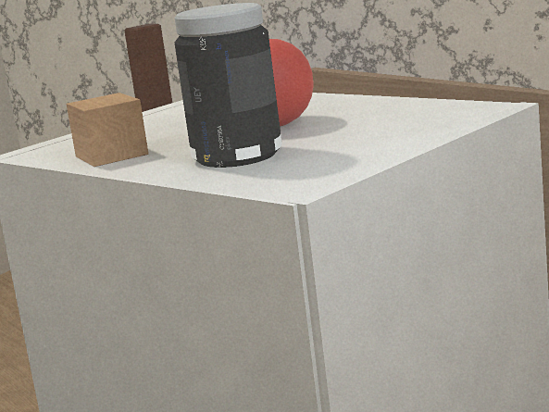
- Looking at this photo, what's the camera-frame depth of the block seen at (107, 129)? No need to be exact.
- Estimated at 85 centimetres.
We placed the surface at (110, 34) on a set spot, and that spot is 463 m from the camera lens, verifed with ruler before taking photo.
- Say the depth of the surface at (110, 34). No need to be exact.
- I think there's been a mix-up: it looks like 463 centimetres, not 463 m.
